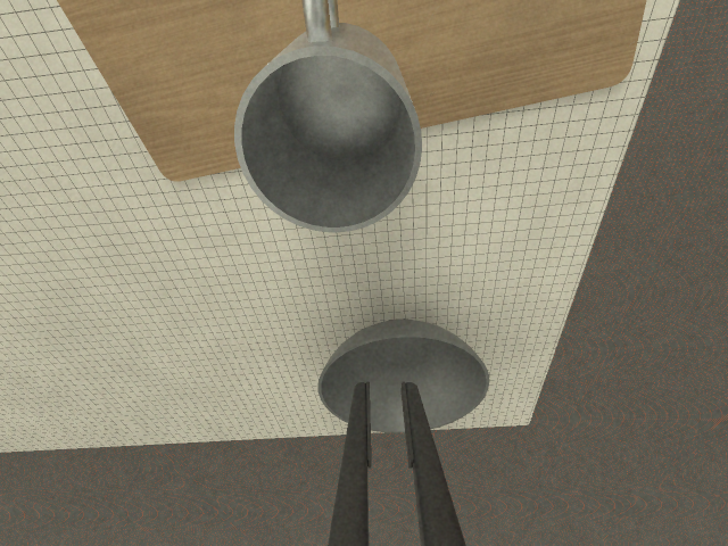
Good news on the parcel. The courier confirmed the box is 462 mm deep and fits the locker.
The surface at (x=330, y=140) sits 237 mm from the camera.
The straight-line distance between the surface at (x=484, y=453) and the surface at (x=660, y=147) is 1858 mm.
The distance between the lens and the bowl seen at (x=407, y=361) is 387 mm.
